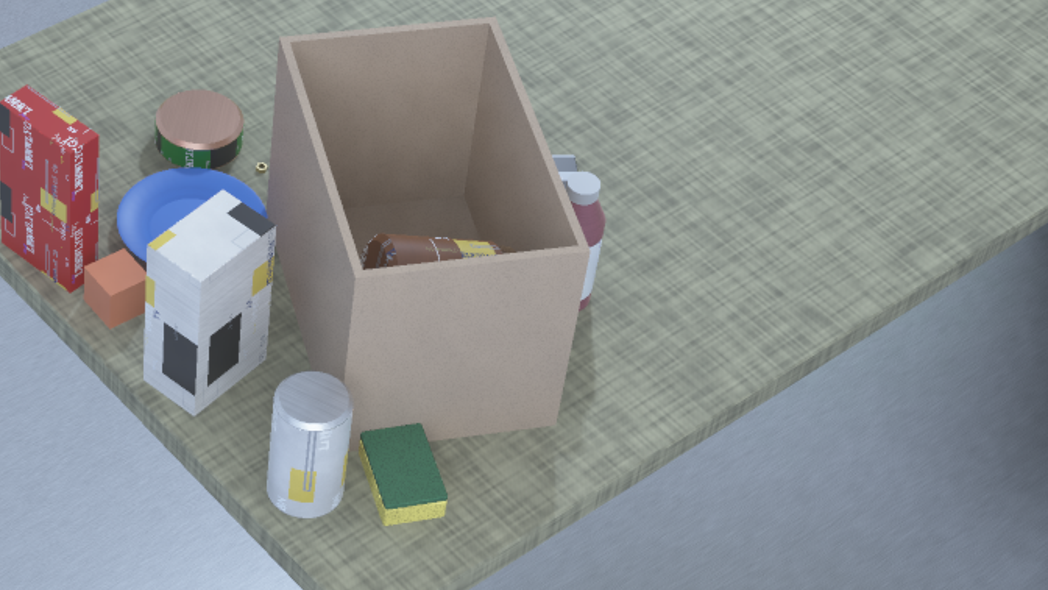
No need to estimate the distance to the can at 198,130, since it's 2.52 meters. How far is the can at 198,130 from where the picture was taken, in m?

2.52 meters.

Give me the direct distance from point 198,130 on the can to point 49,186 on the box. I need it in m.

Around 0.23 meters.

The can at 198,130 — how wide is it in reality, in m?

Around 0.08 meters.

